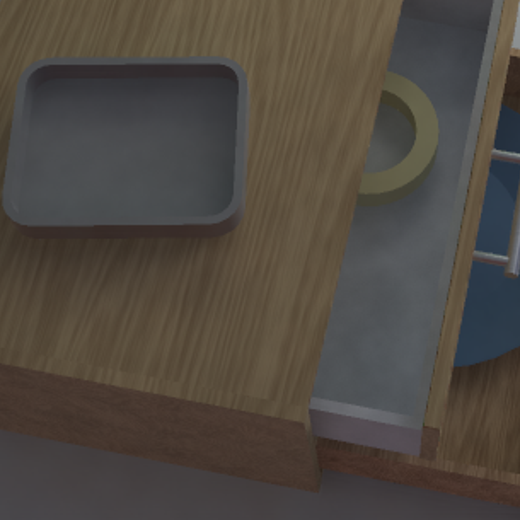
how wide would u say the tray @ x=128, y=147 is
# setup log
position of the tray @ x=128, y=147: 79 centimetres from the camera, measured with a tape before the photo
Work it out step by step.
Depth = 79.0 cm (from the question)
Edges: (9, 147), (248, 147)
Apparent span = 248 - 9 = 239 px
Focal length ≈ 1340 px
Actual span = depth × apparent span / focal length = 79.0 × 239 / 1340 = 14.1 cm
